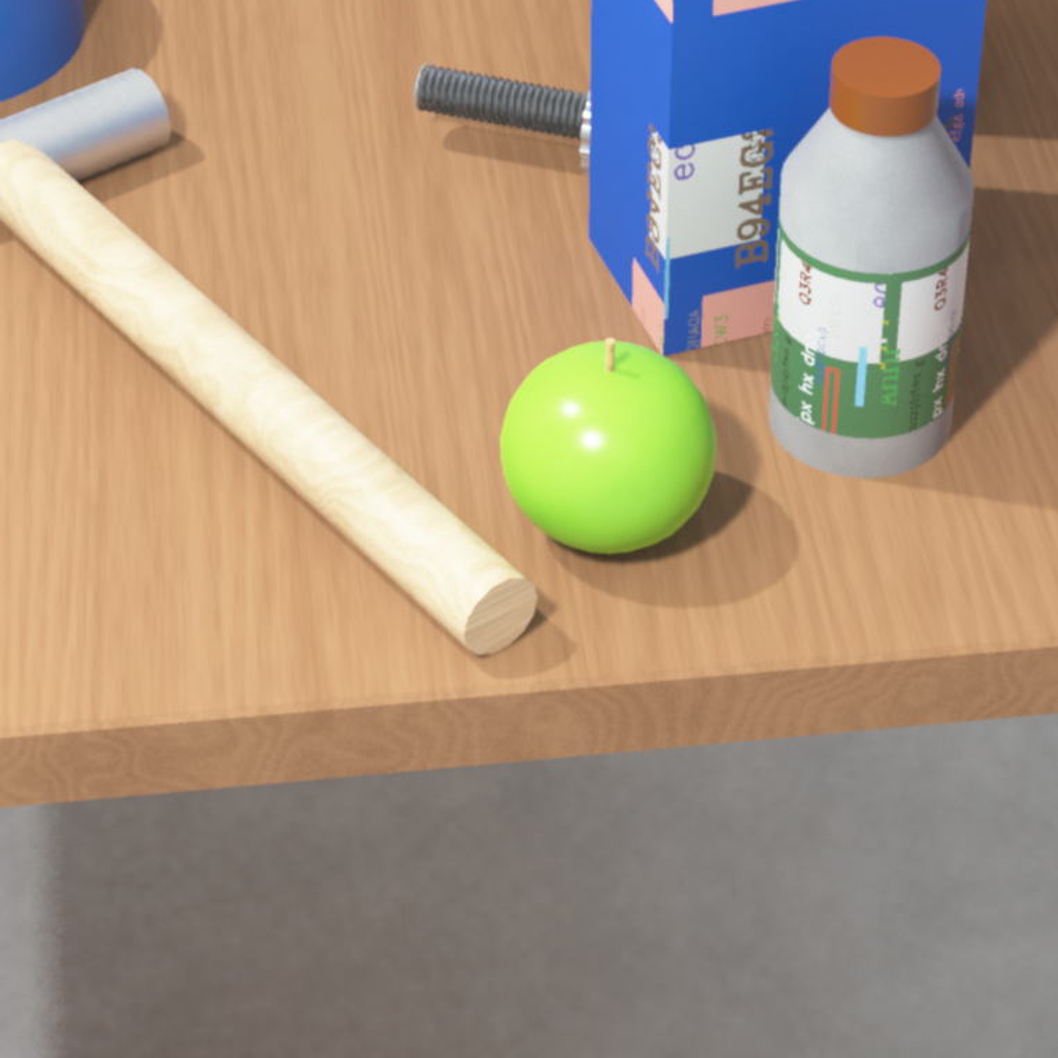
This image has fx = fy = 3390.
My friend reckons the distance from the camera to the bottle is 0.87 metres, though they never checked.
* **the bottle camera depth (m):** 0.941
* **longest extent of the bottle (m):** 0.131
